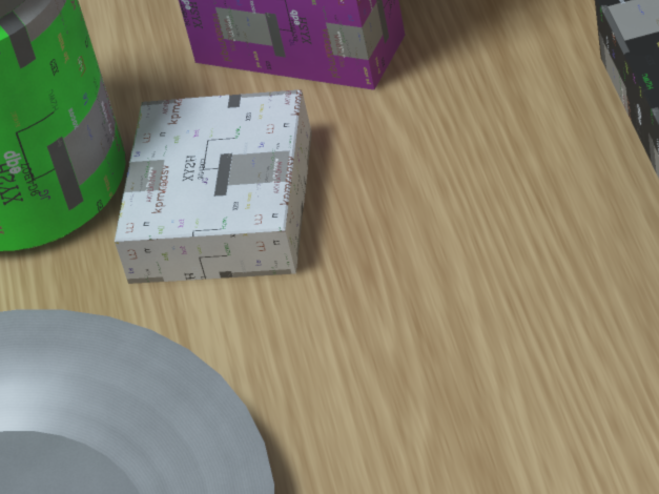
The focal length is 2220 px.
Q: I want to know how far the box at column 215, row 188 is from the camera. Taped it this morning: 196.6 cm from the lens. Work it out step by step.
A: Distance from the camera ≈ 196.6 cm (given)
There's nothing to calculate: the depth is 196.6 cm.
